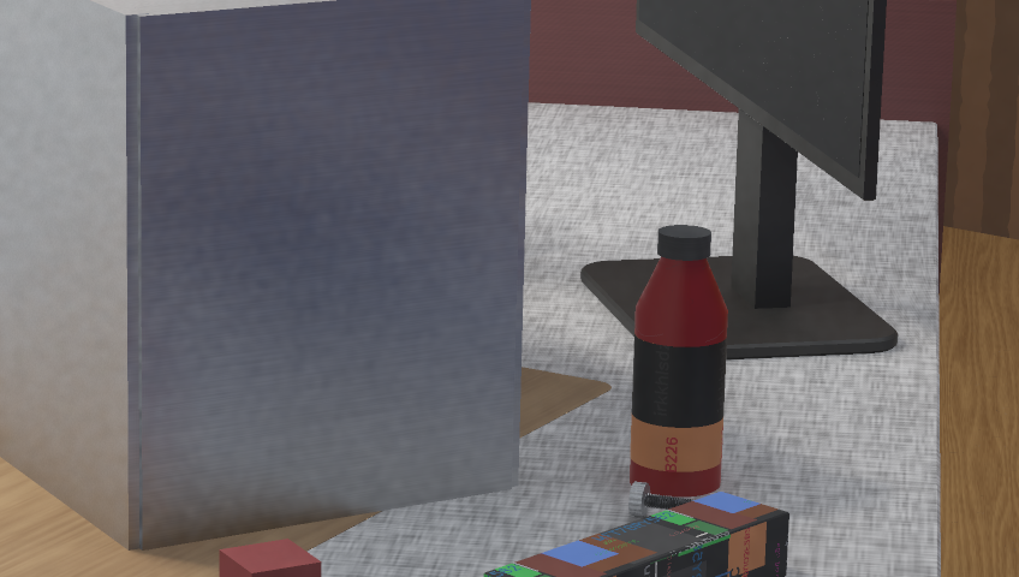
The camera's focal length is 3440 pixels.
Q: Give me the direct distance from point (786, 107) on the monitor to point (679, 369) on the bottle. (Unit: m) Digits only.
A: 0.31
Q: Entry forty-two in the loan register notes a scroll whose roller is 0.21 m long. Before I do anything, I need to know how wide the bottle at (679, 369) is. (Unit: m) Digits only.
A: 0.05
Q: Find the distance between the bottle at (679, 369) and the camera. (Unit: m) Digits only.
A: 1.92
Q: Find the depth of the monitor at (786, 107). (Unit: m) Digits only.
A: 2.18
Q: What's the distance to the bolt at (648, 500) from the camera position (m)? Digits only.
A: 1.91
